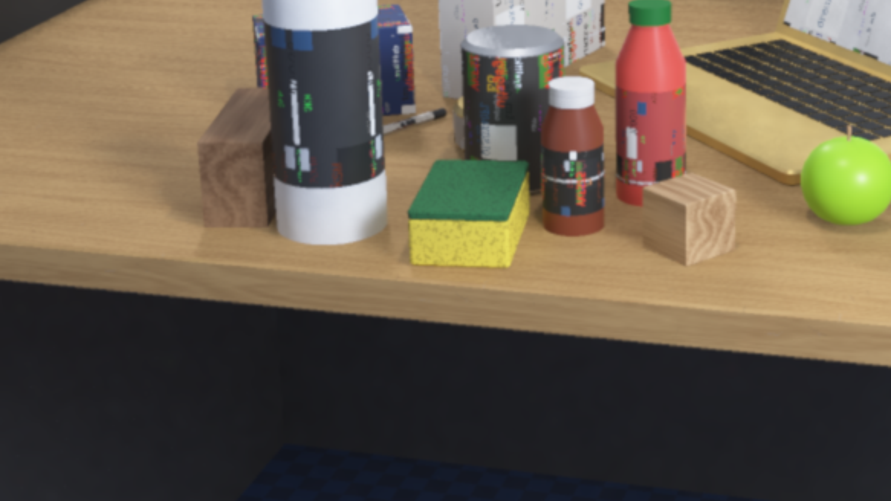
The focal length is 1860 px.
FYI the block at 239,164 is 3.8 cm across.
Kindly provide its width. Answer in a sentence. The true width of the block at 239,164 is 3.8 cm.
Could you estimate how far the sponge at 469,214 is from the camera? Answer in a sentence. The sponge at 469,214 sits 91.1 cm from the camera.
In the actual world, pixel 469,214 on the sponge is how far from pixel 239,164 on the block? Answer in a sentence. Taking depth into account, pixel 469,214 on the sponge and pixel 239,164 on the block are 13.7 cm apart.
